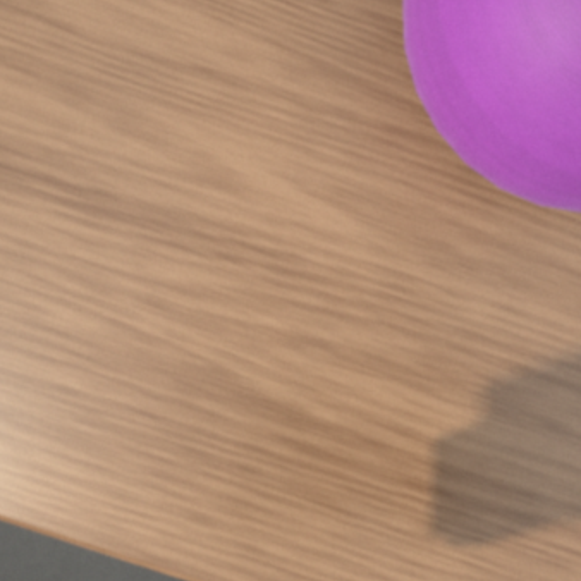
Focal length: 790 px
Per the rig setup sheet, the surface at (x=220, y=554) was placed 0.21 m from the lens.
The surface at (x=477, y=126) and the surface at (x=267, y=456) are 0.1 m apart.
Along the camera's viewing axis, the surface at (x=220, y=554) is 0.21 m out.
